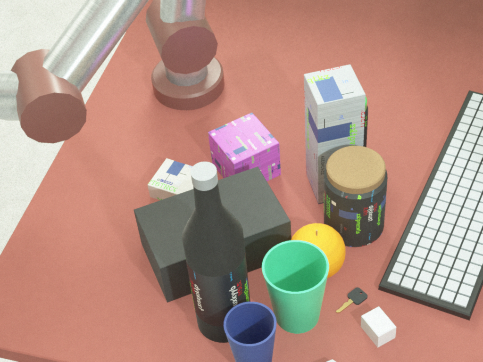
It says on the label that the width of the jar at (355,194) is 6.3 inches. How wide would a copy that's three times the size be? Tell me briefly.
Going by the figure you gave, it's 18.9 inches.

